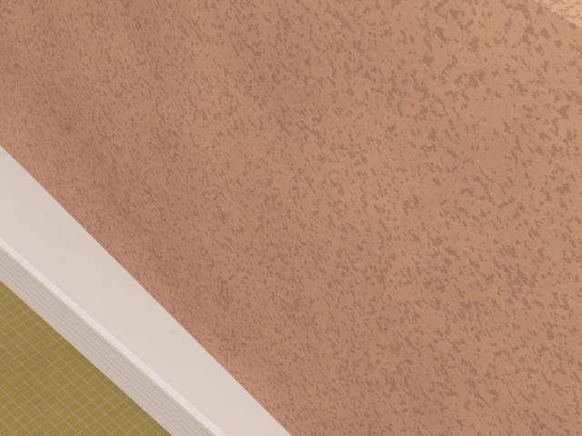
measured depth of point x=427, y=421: 35 centimeters
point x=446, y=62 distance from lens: 27 centimeters
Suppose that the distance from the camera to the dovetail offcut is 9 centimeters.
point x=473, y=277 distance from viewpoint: 30 centimeters
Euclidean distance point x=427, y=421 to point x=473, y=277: 7 centimeters
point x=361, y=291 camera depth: 35 centimeters
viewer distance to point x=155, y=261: 46 centimeters
